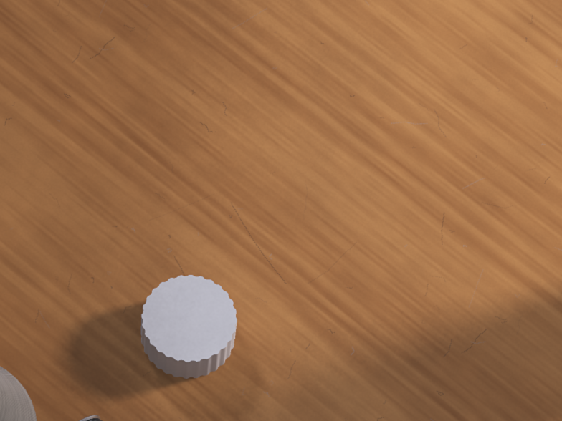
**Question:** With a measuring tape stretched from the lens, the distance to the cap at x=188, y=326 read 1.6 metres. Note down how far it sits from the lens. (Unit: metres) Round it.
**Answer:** 1.6 metres

